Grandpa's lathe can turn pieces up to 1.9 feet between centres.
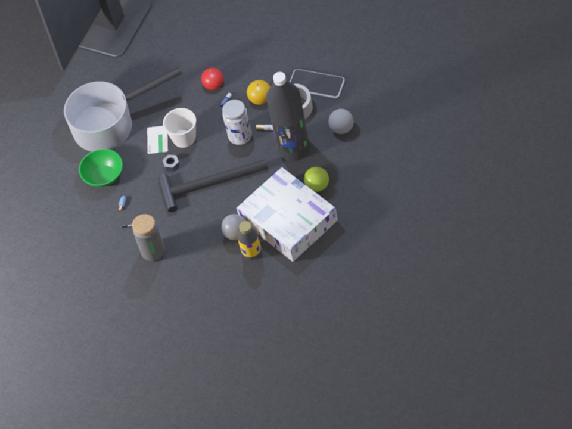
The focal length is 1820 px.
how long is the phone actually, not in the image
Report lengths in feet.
Around 0.5 feet long.
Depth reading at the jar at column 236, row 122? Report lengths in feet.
15.7 feet or so.
